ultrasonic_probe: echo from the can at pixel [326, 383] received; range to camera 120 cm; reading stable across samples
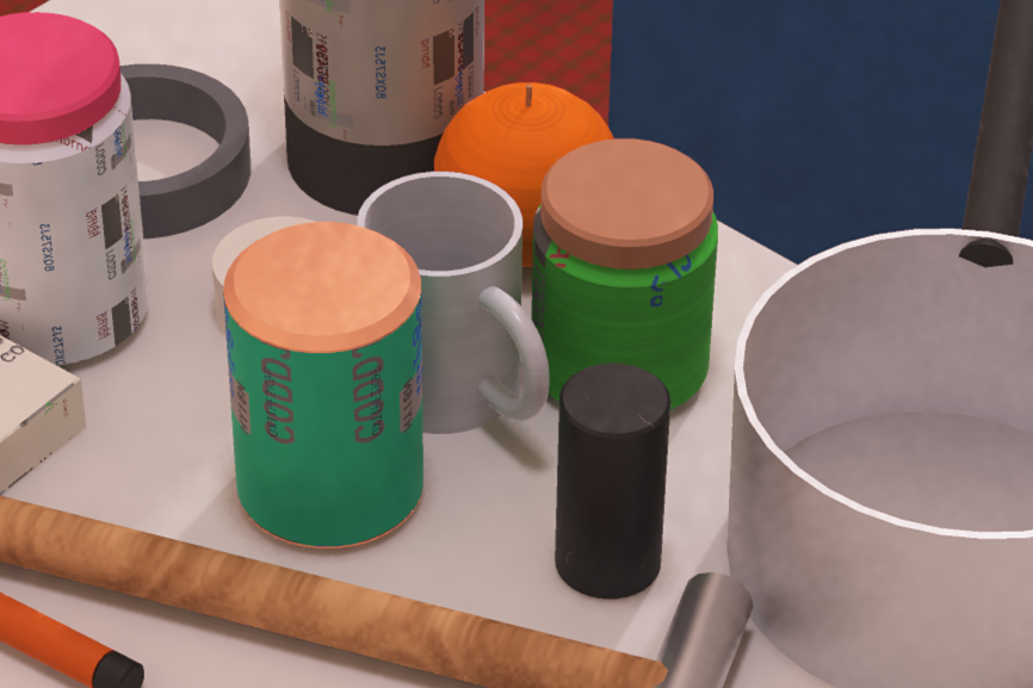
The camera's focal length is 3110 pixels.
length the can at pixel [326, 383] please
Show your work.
Depth: about 120.0 cm, as given
Edge pixels: (320, 222), (329, 547)
Apparent size = sqrt((329 - 320)^2 + (547 - 222)^2) = 325 px
True size = depth * apparent size / focal length = 120.0 * 325 / 3110 = 12.5 cm
